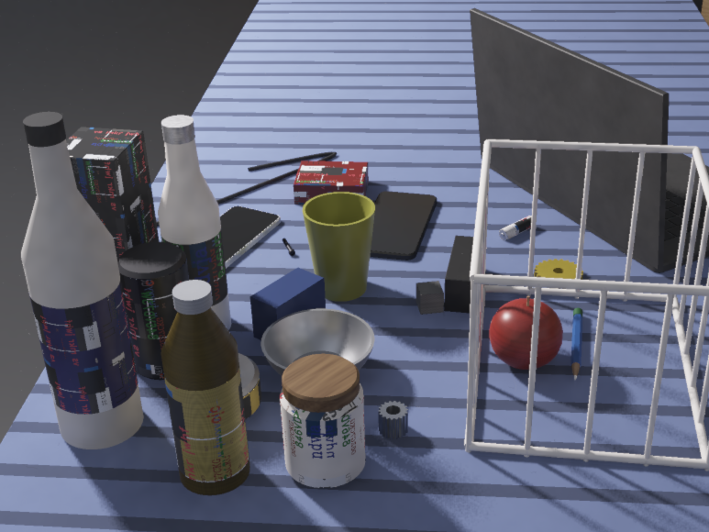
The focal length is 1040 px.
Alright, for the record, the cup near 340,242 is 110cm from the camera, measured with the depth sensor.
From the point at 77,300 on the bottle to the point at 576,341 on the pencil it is 49.4cm.
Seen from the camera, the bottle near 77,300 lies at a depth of 86.7cm.
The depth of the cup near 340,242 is 110cm.
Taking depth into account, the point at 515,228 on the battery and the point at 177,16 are 315.6cm apart.
